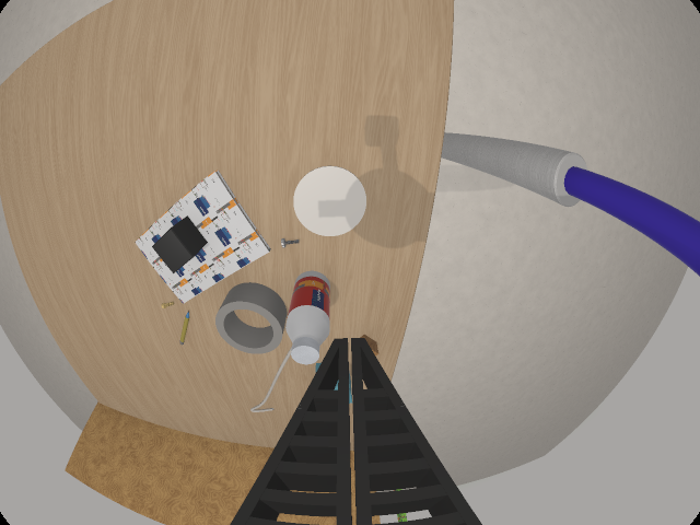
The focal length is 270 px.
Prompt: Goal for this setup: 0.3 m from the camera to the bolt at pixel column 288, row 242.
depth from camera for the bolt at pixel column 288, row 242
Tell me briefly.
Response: 0.342 m or so.

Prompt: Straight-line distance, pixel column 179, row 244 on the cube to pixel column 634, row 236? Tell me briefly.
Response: Straight line: 2.333 m.

